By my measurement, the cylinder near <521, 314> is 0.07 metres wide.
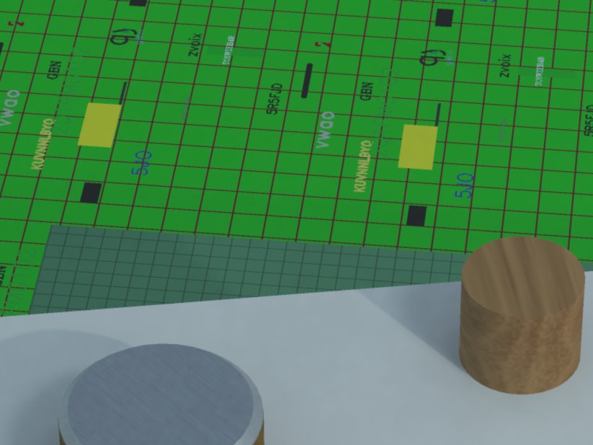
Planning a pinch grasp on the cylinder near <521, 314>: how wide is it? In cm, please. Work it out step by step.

True size ≈ 7.0 cm, as given
So the width is 7.0 cm.
